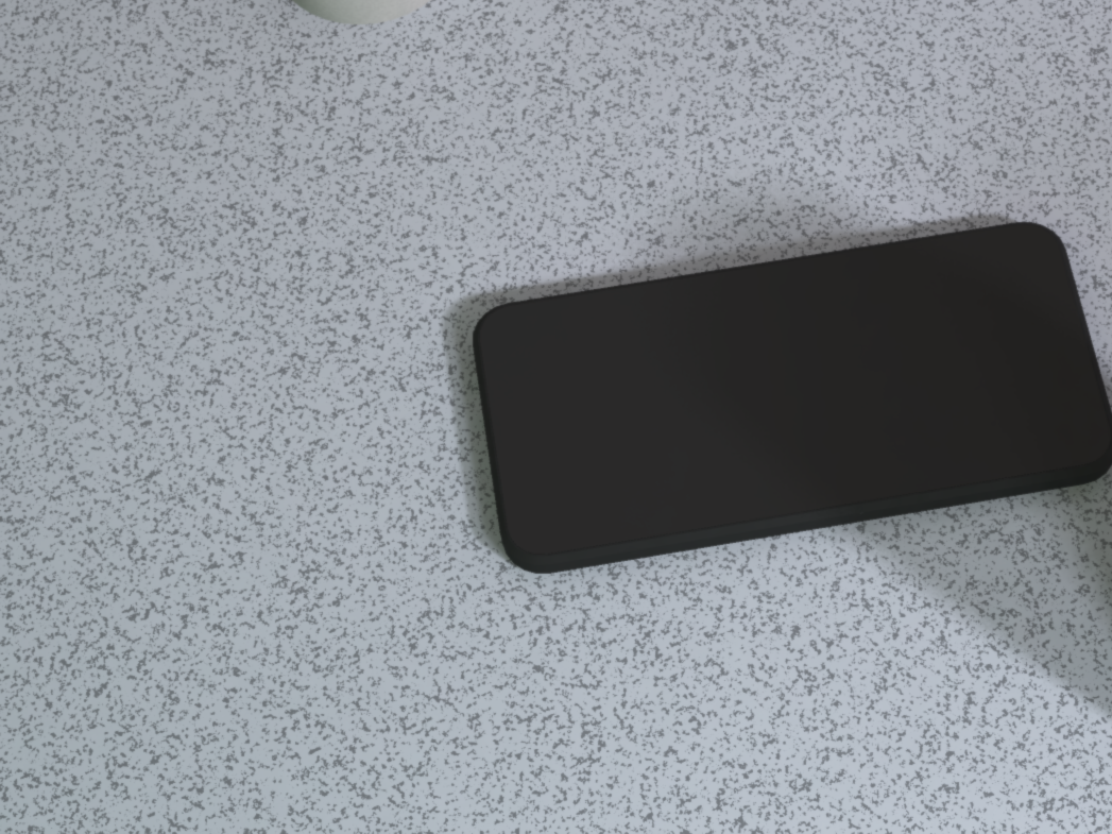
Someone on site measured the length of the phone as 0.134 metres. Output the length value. 0.134 metres
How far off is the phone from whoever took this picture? 0.536 metres
